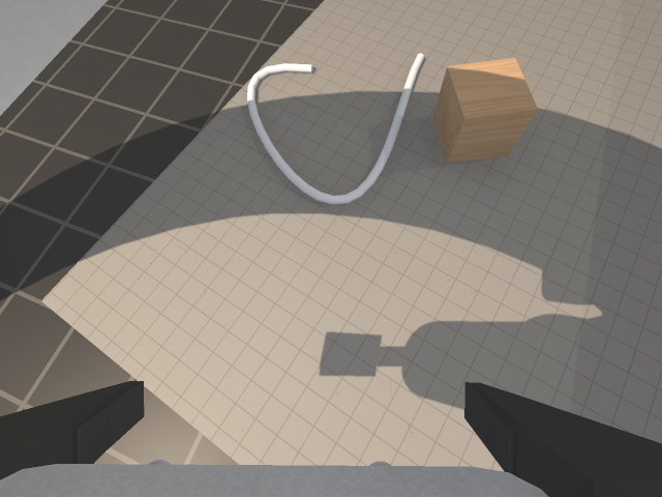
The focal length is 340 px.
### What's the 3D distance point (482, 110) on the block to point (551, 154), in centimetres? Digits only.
8

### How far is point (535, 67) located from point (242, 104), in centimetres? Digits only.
25

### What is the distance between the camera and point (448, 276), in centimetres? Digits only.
23

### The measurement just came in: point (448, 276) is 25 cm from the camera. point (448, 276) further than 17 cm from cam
yes

